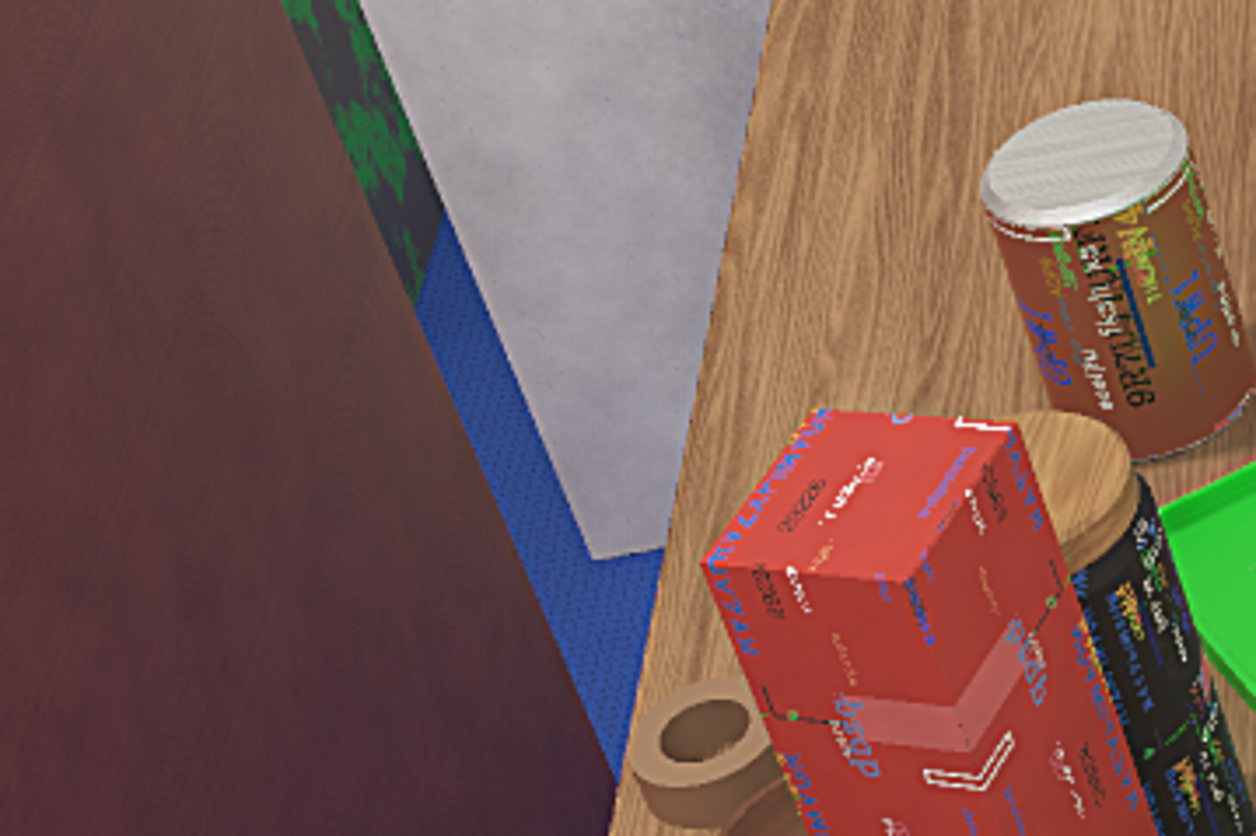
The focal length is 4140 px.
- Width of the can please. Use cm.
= 7.1
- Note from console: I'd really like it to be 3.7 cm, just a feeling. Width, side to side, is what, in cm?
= 7.1
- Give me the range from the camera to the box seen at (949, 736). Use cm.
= 111.9
